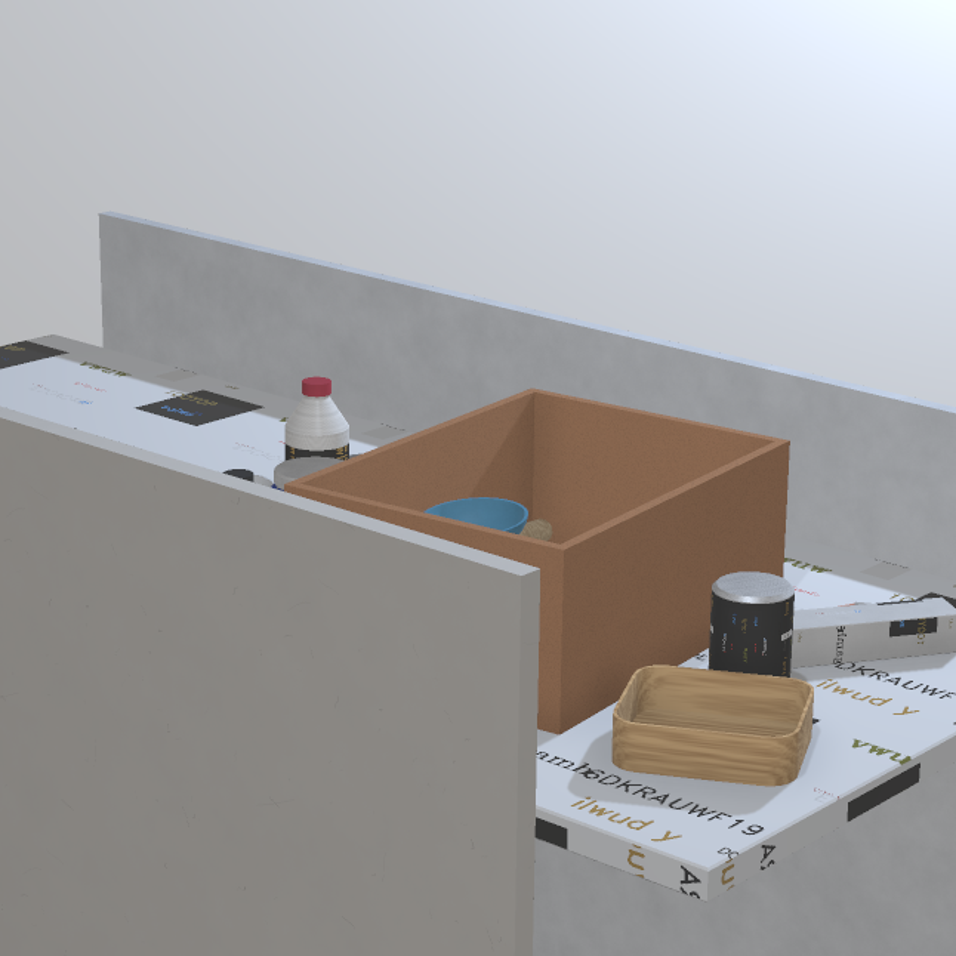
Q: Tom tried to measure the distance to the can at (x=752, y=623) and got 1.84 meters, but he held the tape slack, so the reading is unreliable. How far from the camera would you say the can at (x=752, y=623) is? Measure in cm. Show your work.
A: Real span ≈ 7.2 cm
Edges: (711, 621), (792, 625)
Span in pixels = √((792 − 711)² + (625 − 621)²) = 81 px
Focal length ≈ 2740 px
Depth = focal length × real span / span in pixels = 2740 × 7.2 / 81 = 243.6 cm
